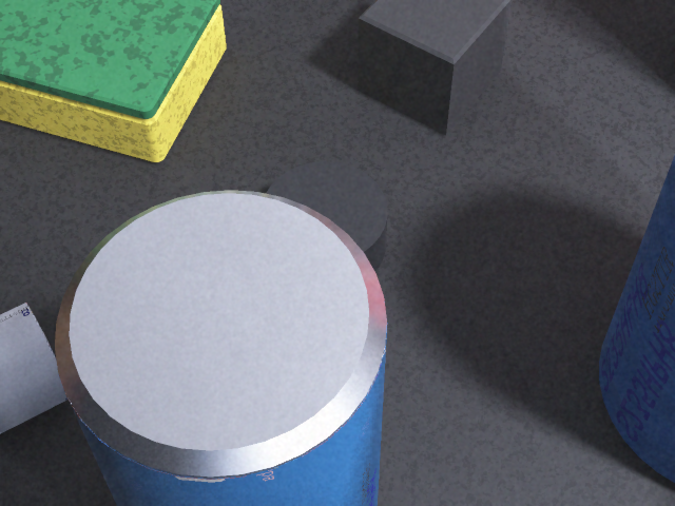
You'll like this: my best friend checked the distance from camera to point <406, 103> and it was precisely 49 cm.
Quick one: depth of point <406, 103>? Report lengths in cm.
49 cm
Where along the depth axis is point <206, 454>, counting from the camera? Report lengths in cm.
26.7 cm
